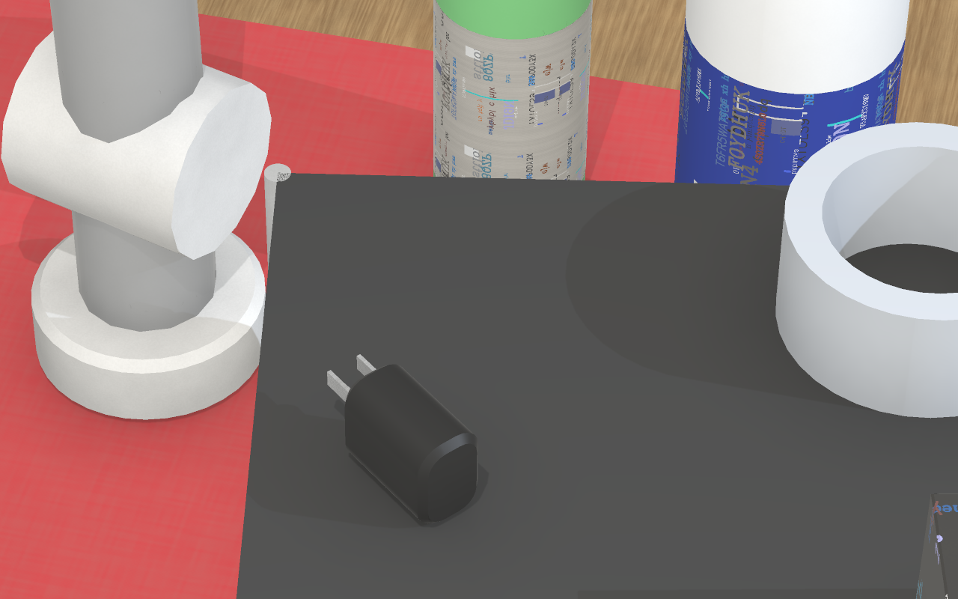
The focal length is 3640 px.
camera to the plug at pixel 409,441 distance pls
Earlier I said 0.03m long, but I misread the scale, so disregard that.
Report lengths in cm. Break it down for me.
Real span ≈ 5.6 cm
Edges: (352, 386), (470, 500)
Span in the image = sqrt((470 - 352)^2 + (500 - 386)^2) = 164 px
Distance from the camera = focal length * real span / span in the image = 3640 * 5.6 / 164 = 124.3 cm
